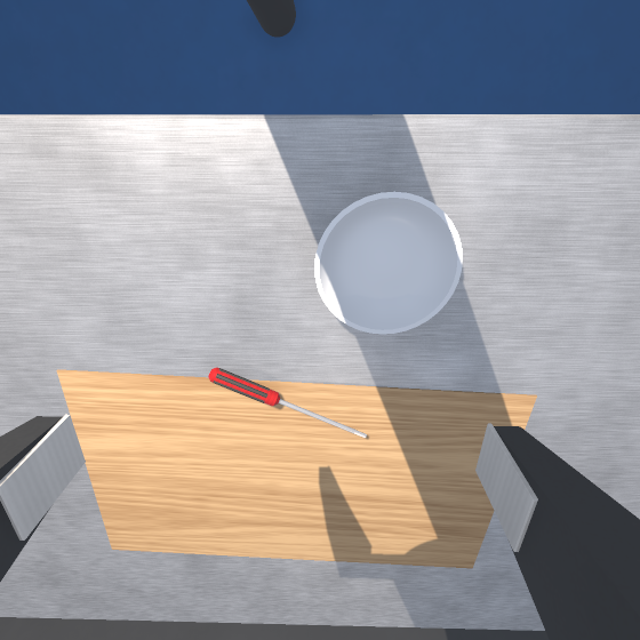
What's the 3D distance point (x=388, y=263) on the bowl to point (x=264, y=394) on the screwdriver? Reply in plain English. The direct distance between point (x=388, y=263) on the bowl and point (x=264, y=394) on the screwdriver works out to 12.6 centimetres.
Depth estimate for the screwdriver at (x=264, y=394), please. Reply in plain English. The distance from the camera to the screwdriver at (x=264, y=394) is 26.3 centimetres.
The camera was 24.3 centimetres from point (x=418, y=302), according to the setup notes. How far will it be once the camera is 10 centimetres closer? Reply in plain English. Going by the figure you gave, it's 14.3 centimetres.
